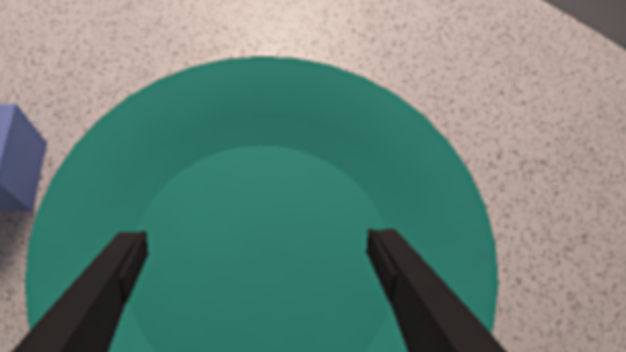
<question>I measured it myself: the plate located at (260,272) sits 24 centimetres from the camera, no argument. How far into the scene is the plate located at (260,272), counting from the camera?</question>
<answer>24 centimetres</answer>
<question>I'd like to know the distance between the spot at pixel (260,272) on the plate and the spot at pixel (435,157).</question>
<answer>around 11.6 centimetres</answer>
